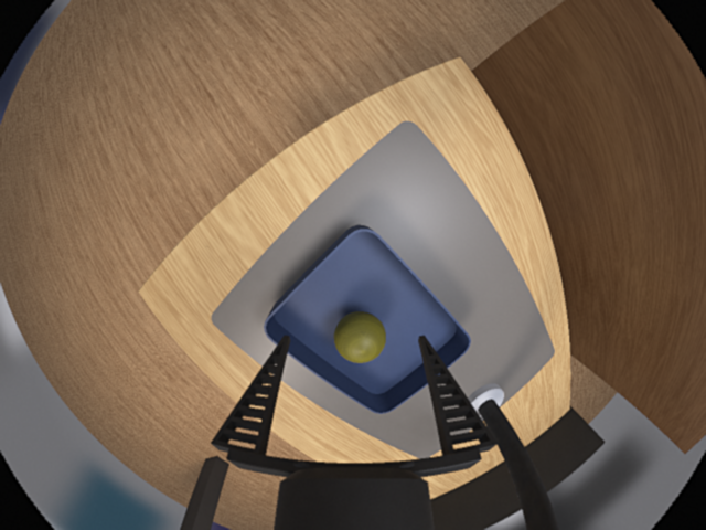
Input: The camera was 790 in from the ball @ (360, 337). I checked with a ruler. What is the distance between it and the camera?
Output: That 790 in doesn't fit this picture. I'd estimate 10.8 in.
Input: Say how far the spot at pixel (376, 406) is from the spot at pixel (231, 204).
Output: roughly 14.2 in
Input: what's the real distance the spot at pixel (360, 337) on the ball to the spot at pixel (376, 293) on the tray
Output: roughly 2.9 in
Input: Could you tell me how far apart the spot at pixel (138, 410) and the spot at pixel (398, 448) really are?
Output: roughly 90.3 in
